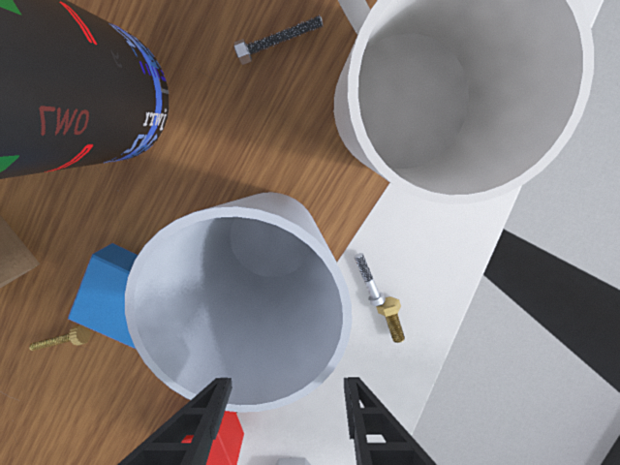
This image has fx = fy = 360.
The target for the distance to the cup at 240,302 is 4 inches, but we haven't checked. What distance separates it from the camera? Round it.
7 inches
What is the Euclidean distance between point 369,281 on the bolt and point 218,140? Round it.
5 inches
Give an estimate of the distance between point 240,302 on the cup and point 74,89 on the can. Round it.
4 inches
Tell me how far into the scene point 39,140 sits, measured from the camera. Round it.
4 inches
